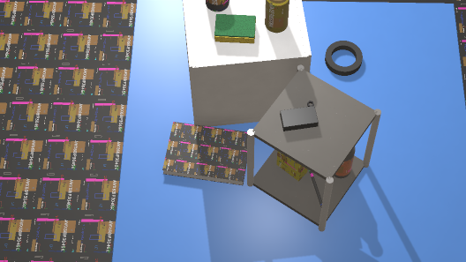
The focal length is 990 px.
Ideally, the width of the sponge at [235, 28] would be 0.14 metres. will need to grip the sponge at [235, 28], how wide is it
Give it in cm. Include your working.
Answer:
Depth ≈ 264.3 cm
Edge pixels: (215, 27), (254, 29)
Apparent size = √((254 − 215)² + (29 − 27)²) = 39 px
Physical size = depth × apparent size / focal length = 264.3 × 39 / 990 = 10.4 cm
